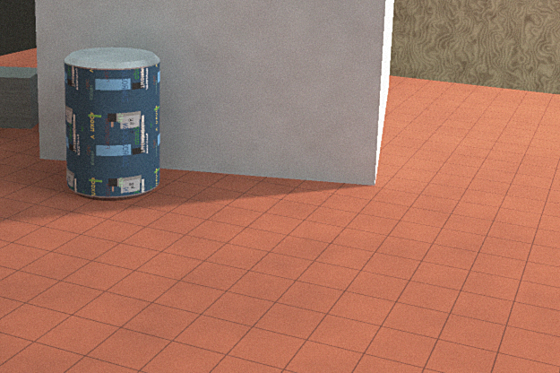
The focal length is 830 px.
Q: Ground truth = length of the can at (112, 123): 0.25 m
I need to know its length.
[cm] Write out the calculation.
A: True size ≈ 25.0 cm (as stated)
There's nothing to calculate: the length is 25.0 cm.
